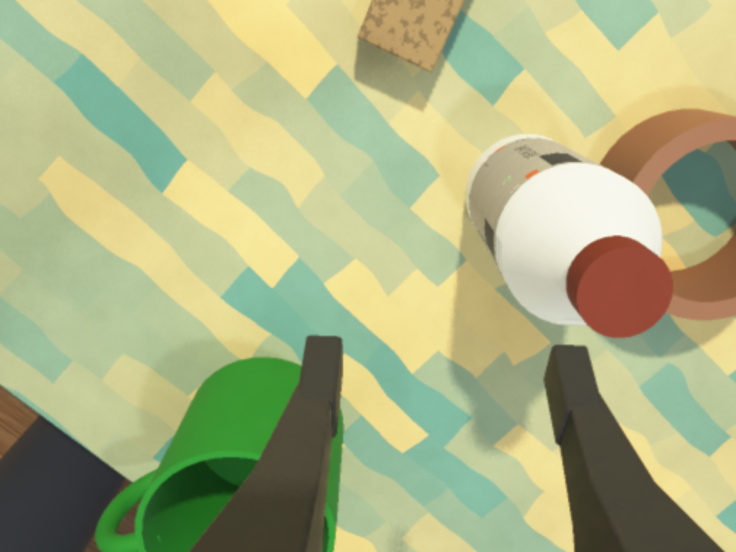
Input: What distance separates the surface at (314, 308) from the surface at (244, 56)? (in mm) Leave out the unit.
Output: 131
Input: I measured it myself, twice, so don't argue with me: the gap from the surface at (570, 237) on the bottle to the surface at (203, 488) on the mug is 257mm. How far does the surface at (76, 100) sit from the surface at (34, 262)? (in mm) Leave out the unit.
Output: 87
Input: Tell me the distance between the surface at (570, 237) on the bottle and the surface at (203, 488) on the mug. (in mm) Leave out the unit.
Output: 257
